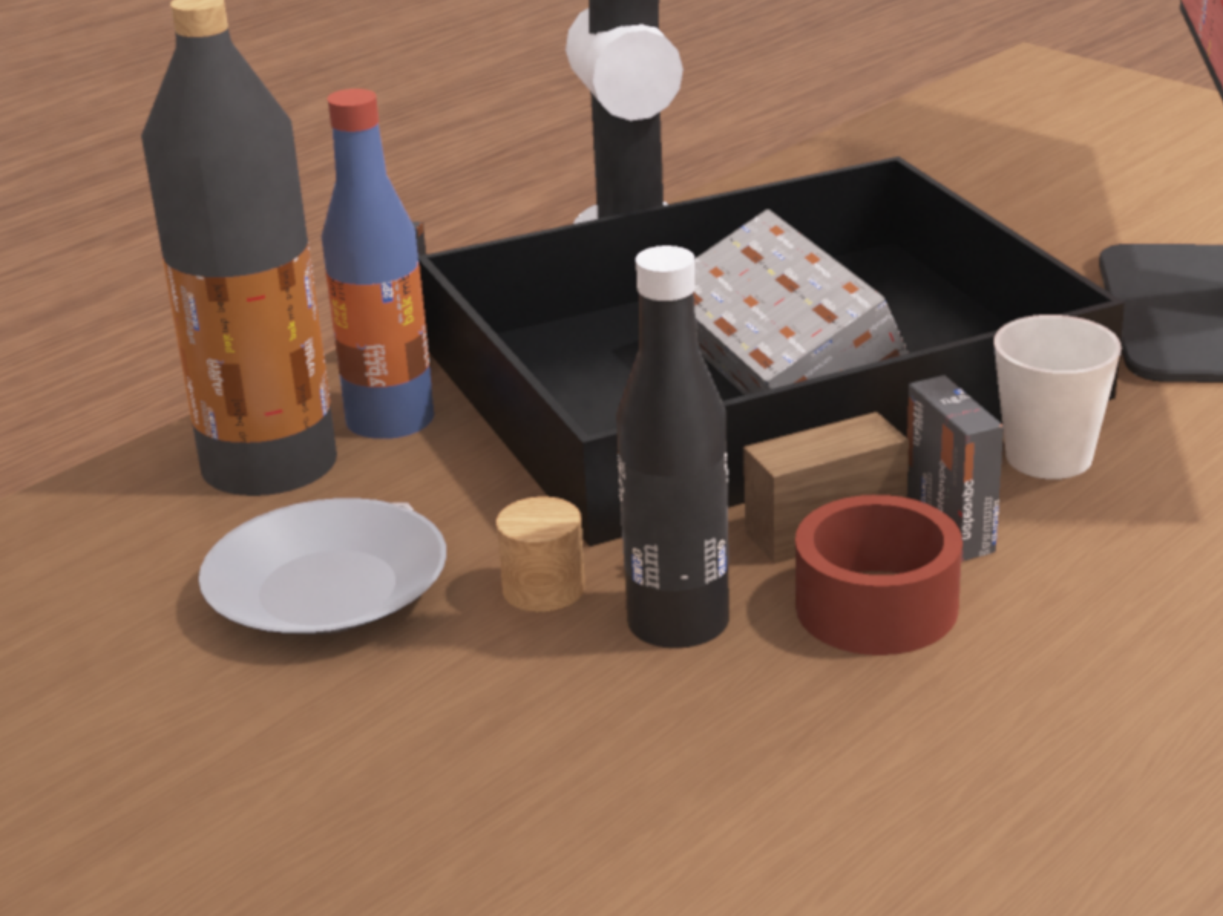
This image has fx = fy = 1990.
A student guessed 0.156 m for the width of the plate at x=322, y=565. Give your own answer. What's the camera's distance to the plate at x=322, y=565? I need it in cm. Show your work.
Physical size ≈ 14.0 cm
Opposite edges: (203, 566), (442, 566)
Apparent size = 442 − 203 = 239 px
Depth = focal length × physical size ÷ apparent size = 1990 × 14.0 ÷ 239 = 116.6 cm
